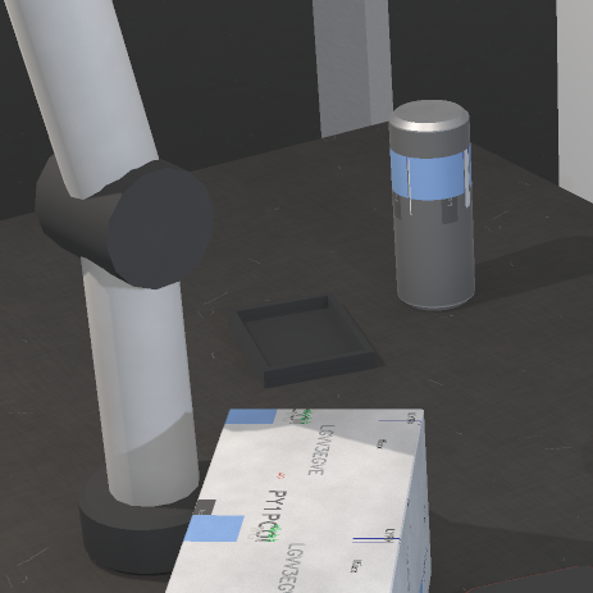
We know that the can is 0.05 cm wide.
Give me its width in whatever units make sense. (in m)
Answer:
0.05 cm can't be right. It looks like about 0.05 metres.
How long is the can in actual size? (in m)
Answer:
Looks like 0.14 metres.
